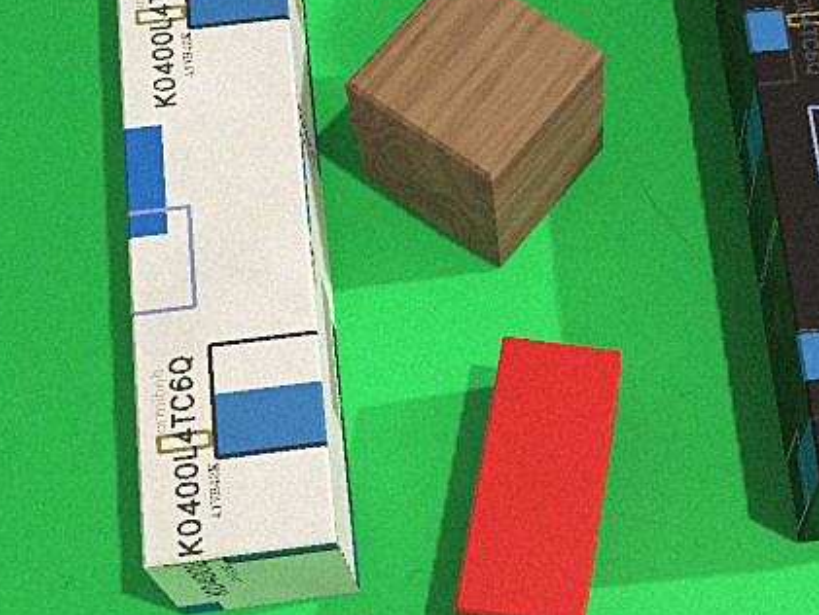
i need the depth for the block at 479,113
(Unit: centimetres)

35.8 cm.

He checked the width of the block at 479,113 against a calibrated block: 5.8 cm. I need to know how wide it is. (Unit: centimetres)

5.8 cm.

